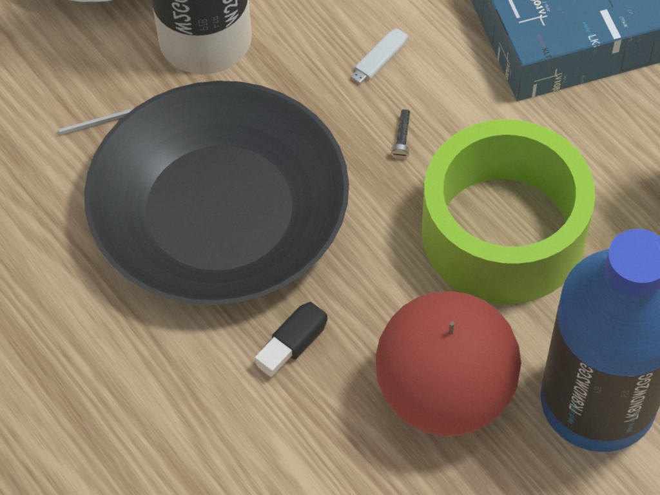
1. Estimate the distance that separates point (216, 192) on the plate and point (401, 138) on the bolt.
About 11.8cm apart.
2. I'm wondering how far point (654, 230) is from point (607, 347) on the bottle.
Estimated: 18.8cm.
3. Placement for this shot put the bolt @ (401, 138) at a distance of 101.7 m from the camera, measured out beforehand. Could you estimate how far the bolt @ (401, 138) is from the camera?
It looks closer to 101.7cm, so I'd double-check that 101.7 m.
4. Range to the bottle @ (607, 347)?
It's about 82.1cm away.
